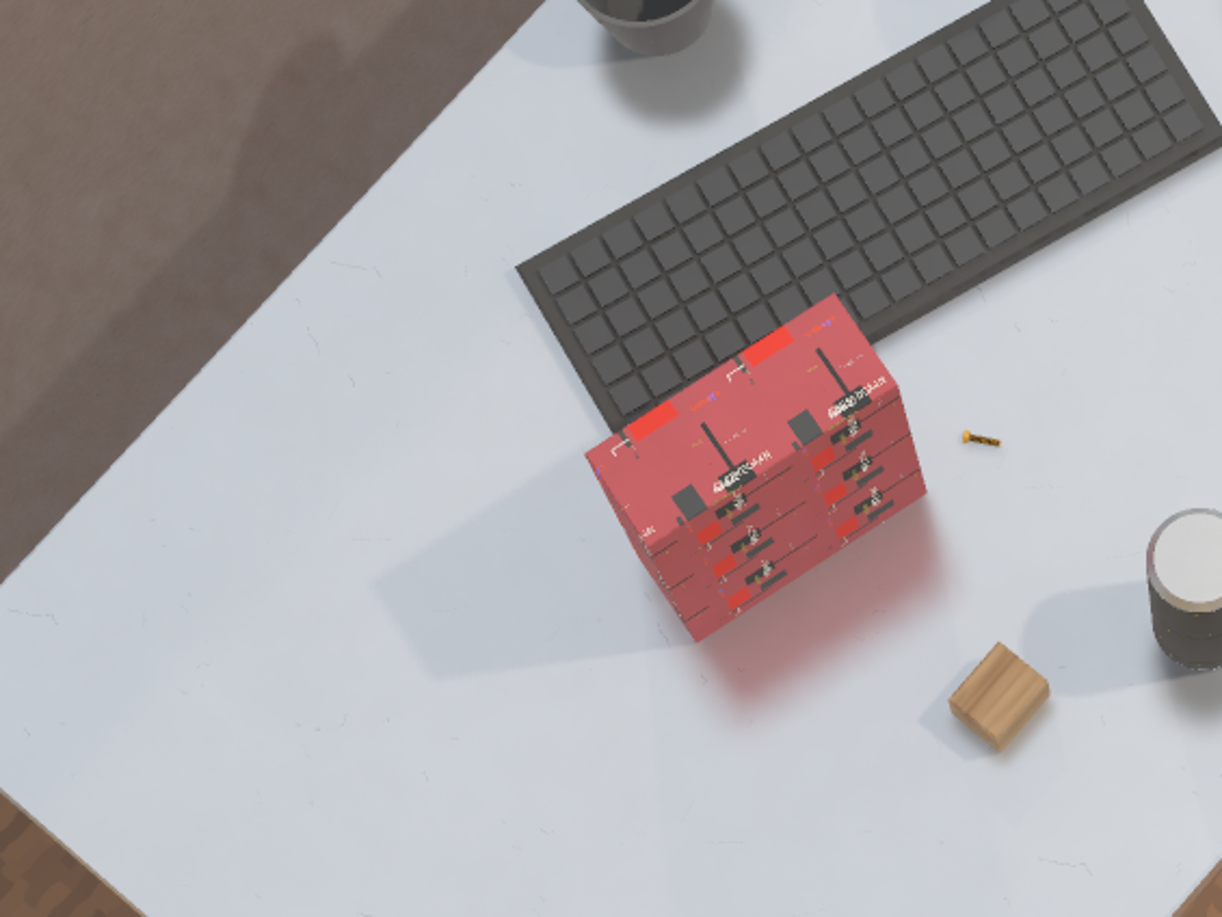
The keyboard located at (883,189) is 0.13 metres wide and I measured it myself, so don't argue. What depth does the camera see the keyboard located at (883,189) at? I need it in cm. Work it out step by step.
True span ≈ 13.0 cm (as stated)
Endpoints: (815, 101), (931, 308)
Span in the image = √((931 − 815)² + (308 − 101)²) = 237 px
Focal length ≈ 4780 px
Distance = focal length × true span ÷ span in the image = 4780 × 13.0 ÷ 237 = 262.2 cm
